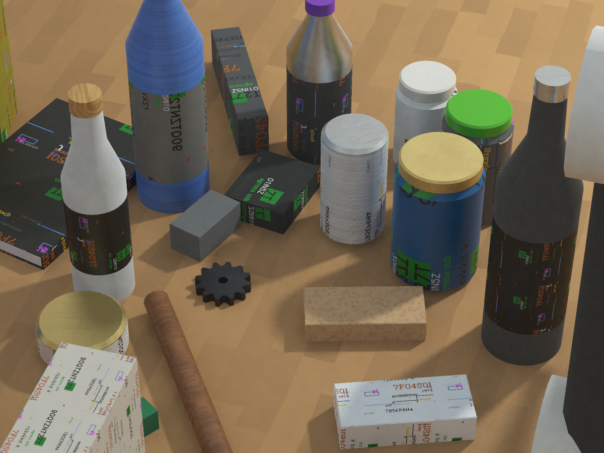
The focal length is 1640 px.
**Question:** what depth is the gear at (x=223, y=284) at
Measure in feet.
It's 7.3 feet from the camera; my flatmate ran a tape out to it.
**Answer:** 7.3 feet.

